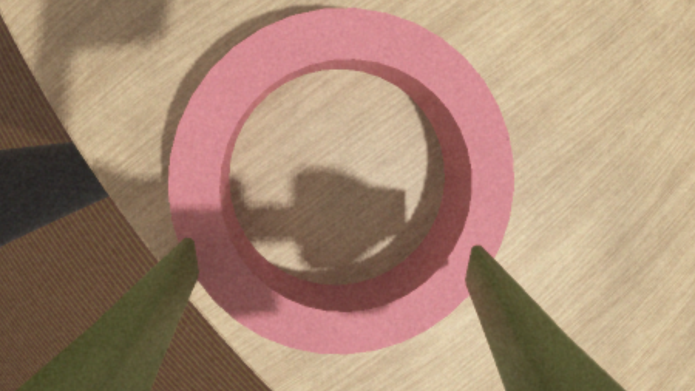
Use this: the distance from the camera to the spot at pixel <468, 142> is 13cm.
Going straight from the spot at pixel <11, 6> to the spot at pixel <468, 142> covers 17.3cm.
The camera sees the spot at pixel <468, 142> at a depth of 13cm.
